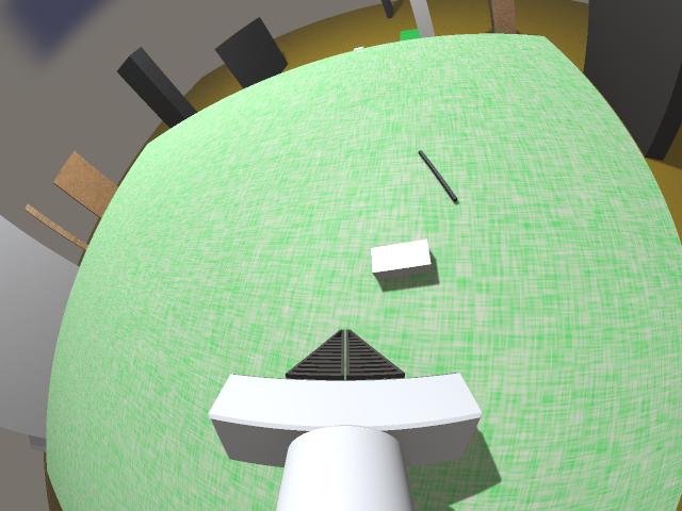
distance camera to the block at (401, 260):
17 cm
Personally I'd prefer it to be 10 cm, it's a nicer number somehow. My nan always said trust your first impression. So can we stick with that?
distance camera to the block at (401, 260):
17 cm
